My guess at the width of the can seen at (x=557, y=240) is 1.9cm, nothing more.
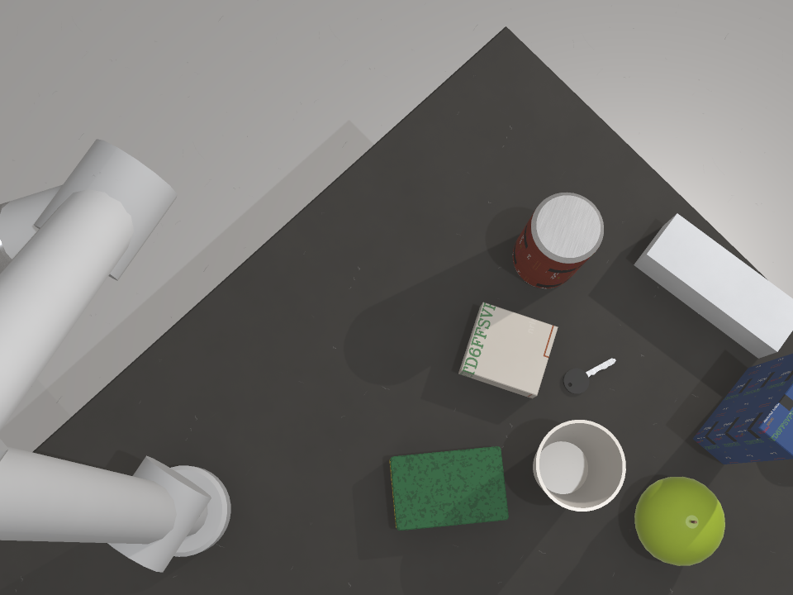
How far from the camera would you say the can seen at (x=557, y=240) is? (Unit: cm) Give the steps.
True span ≈ 6.3 cm
Edge pixels: (532, 215), (581, 265)
Apparent span = √((581 - 532)² + (265 - 215)²) = 70 px
Focal length ≈ 1010 px
Depth = focal length · true span / apparent span = 1010 · 6.3 / 70 = 90.9 cm
